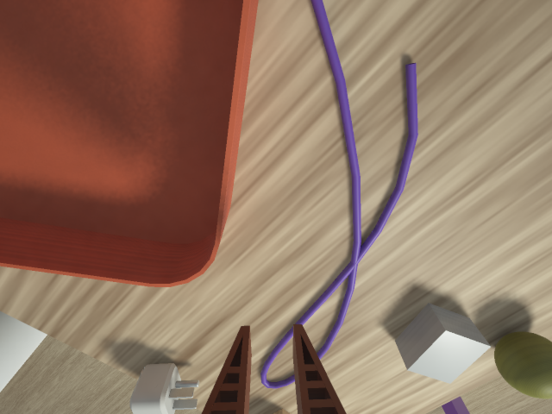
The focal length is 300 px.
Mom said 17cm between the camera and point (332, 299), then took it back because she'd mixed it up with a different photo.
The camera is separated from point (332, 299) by 20.3cm.
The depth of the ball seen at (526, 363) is 18.9cm.
